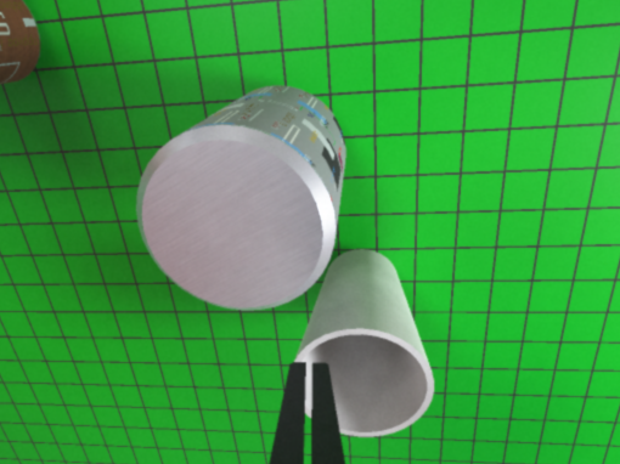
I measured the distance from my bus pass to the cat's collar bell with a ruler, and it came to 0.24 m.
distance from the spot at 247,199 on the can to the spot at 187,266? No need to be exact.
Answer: 0.04 m
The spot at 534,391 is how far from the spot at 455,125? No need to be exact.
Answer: 0.2 m
